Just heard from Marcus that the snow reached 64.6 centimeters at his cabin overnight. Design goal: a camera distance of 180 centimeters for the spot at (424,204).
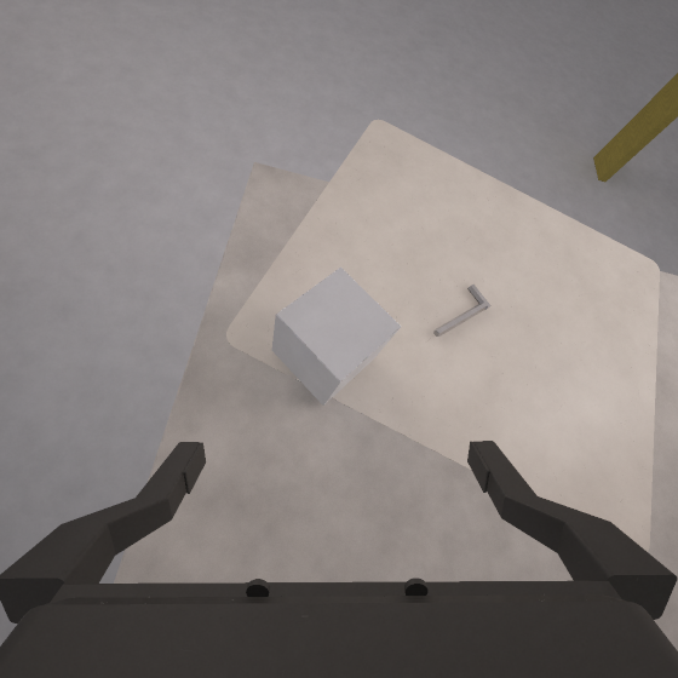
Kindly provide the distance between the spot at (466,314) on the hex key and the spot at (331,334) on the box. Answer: 20.9 centimeters
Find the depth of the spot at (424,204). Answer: 51 centimeters
